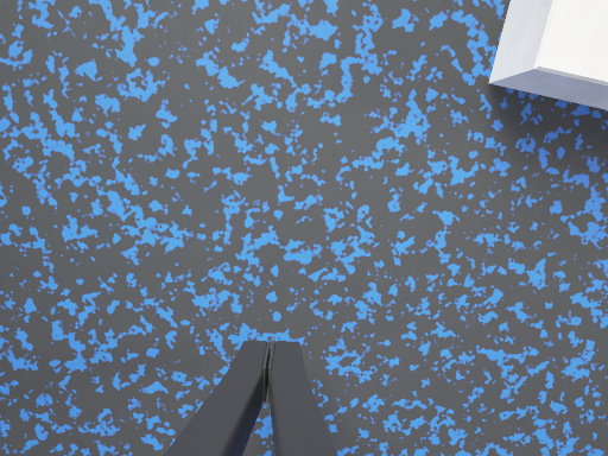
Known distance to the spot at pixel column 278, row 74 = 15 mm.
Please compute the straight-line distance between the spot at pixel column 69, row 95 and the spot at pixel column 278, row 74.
~6.7 cm.

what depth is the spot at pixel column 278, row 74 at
Roughly 15.1 cm. The 15 mm figure must have the wrong number or unit.

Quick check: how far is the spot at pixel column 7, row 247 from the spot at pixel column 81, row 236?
~2.5 cm.

